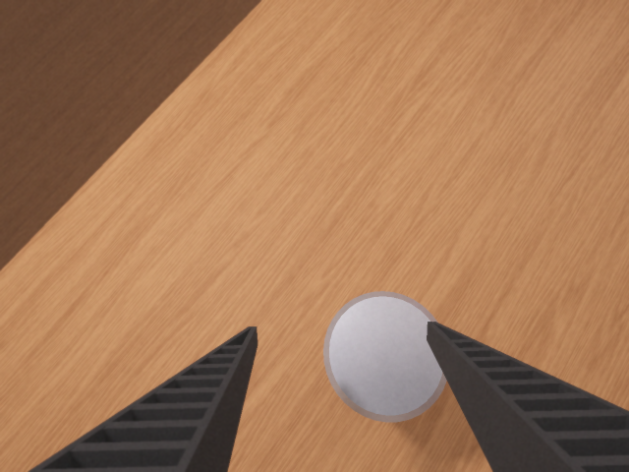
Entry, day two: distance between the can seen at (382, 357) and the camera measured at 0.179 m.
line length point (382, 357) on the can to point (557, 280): 0.183 m
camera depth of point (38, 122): 1.402 m
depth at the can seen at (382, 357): 0.179 m
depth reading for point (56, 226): 0.364 m
